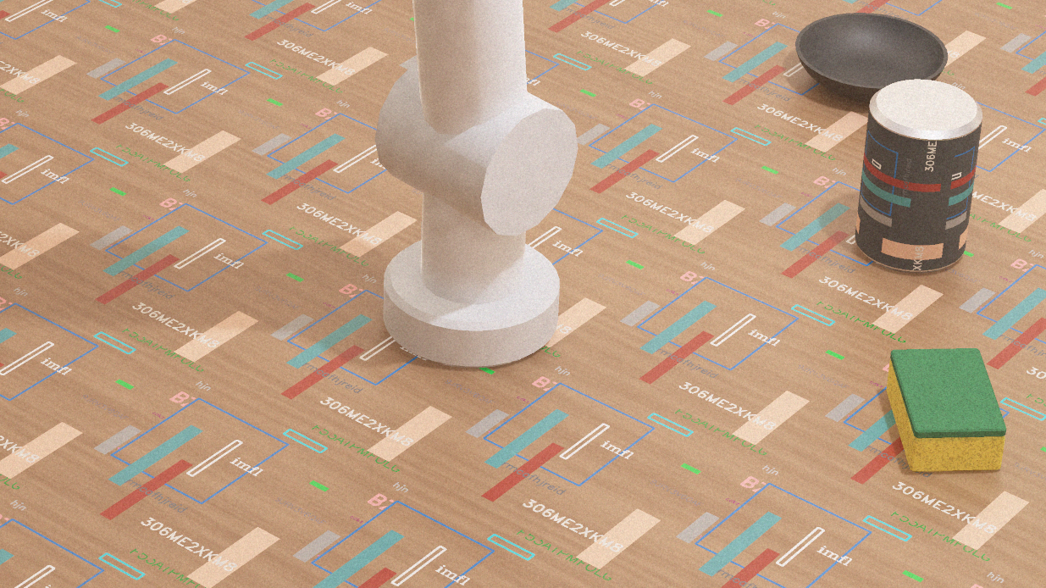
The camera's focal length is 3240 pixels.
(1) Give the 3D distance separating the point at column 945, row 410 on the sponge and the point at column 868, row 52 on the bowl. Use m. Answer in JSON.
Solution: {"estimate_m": 0.48}
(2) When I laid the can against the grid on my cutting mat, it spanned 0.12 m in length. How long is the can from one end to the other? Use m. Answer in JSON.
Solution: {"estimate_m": 0.12}
